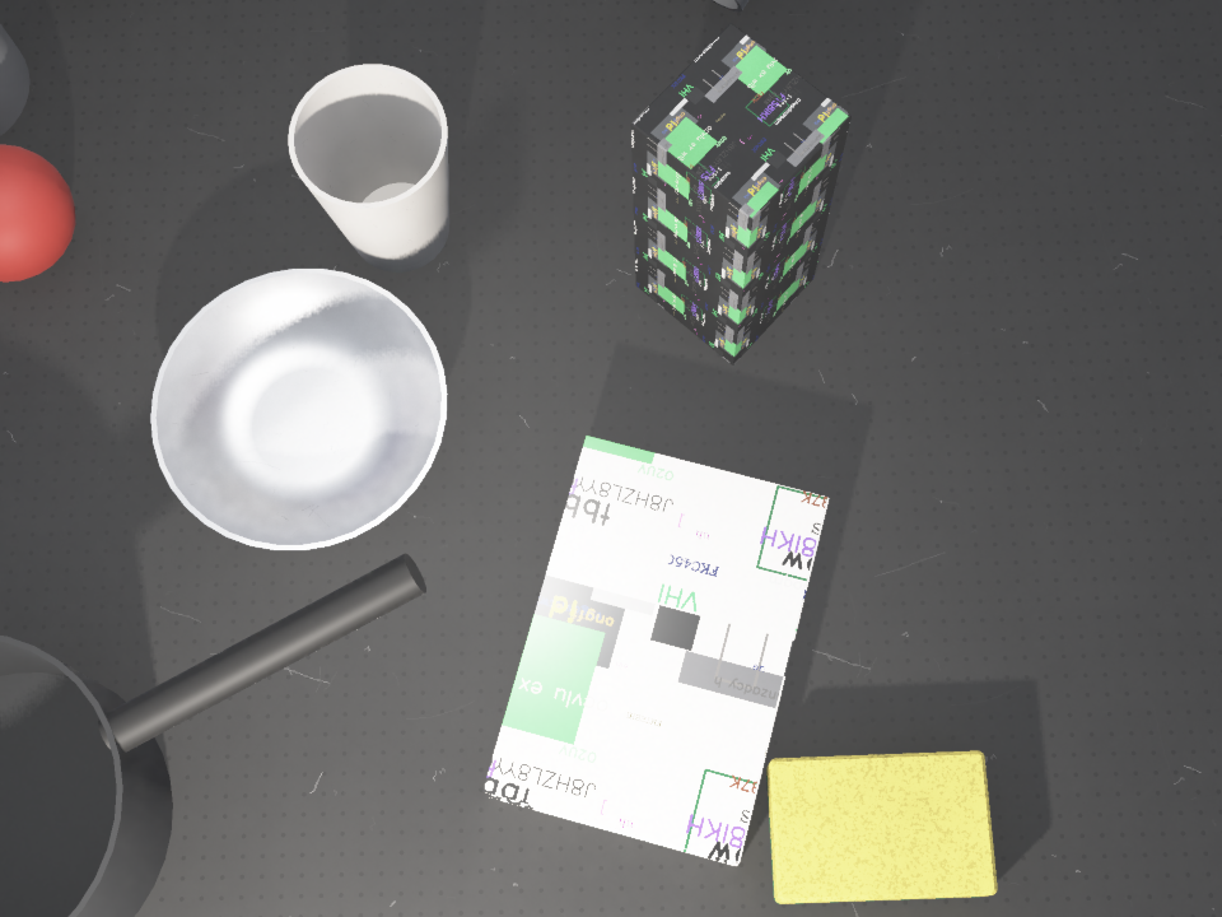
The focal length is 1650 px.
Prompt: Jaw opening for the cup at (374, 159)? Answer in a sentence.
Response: Width-wise, the cup at (374, 159) comes in at 82 millimetres.

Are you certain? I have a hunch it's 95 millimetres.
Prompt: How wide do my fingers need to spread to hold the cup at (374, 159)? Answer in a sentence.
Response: The span of the cup at (374, 159) from edge to edge is 82 millimetres.

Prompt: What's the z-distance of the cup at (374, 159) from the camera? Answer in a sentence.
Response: The z-distance from the camera to the cup at (374, 159) is 955 millimetres.

